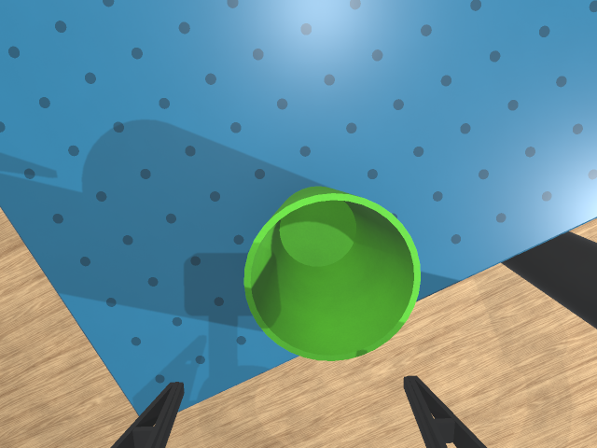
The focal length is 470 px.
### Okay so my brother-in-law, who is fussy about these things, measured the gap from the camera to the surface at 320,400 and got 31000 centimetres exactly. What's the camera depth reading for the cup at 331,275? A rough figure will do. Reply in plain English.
It's 29 centimetres away.

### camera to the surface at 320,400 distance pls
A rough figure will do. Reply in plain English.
Roughly 102 centimetres. The 31000 centimetres figure must have the wrong number or unit.

